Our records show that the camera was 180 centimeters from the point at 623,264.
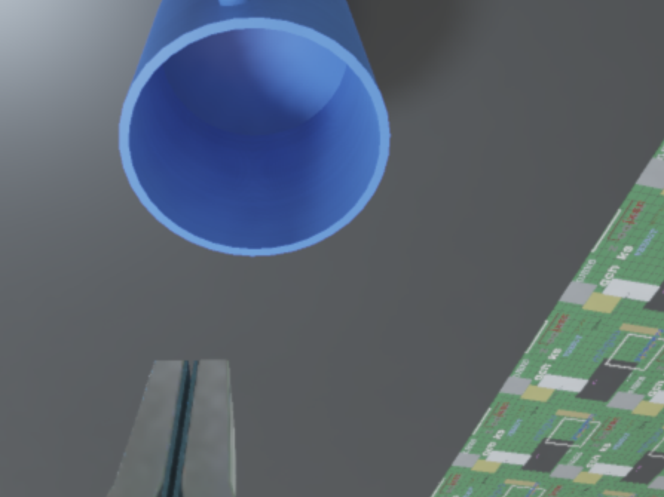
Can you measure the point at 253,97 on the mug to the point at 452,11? 12.4 centimeters
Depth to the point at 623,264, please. 180 centimeters, as you mentioned.
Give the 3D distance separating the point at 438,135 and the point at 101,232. It comes to 23.6 centimeters.
